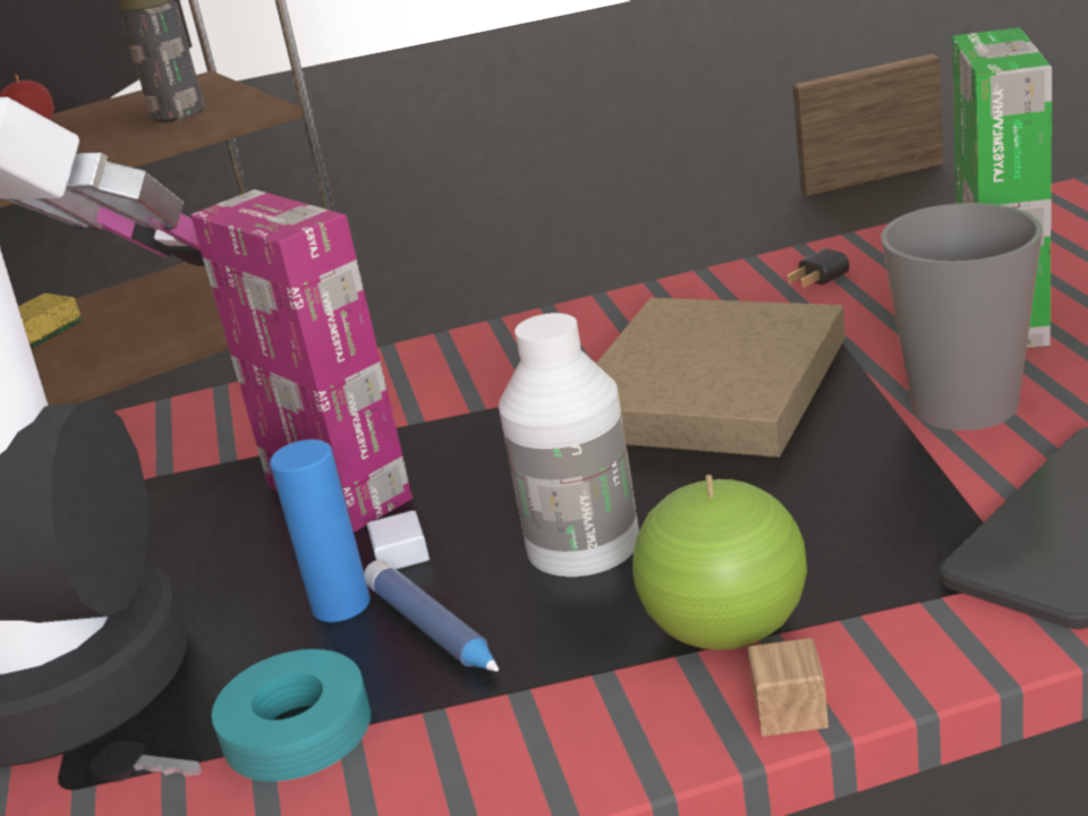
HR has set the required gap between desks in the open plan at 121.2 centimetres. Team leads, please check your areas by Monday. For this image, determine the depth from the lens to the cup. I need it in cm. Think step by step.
Real size ≈ 7.2 cm
Edge pixels: (893, 306), (1029, 324)
Size in pixels = sqrt((1029 - 893)^2 + (324 - 306)^2) = 137 px
Focal length ≈ 1450 px
Distance from the camera = focal length * real size / size in pixels = 1450 * 7.2 / 137 = 76.2 cm
